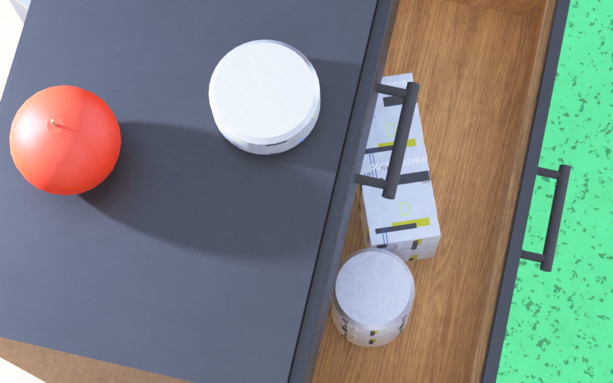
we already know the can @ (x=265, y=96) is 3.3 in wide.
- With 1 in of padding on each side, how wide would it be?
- It works out to 5.3 in.
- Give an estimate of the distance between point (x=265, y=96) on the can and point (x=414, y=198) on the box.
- The straight-line distance between point (x=265, y=96) on the can and point (x=414, y=198) on the box is 9.6 in.
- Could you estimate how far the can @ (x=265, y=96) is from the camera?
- The depth at the can @ (x=265, y=96) is 39.3 in.
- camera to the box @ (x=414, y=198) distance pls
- Seen from the camera, the box @ (x=414, y=198) lies at a depth of 46.9 in.
